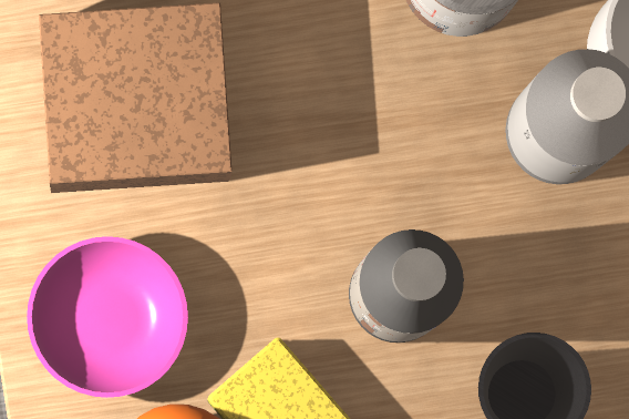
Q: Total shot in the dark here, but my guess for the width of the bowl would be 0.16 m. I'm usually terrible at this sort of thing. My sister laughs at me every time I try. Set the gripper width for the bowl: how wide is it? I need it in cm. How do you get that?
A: Distance from the camera ≈ 241.3 cm
Opposite edges: (50, 260), (163, 373)
Apparent size = √((163 - 50)² + (373 - 260)²) = 160 px
Focal length ≈ 3960 px
Physical size = distance from the camera × apparent size / focal length = 241.3 × 160 / 3960 = 9.7 cm
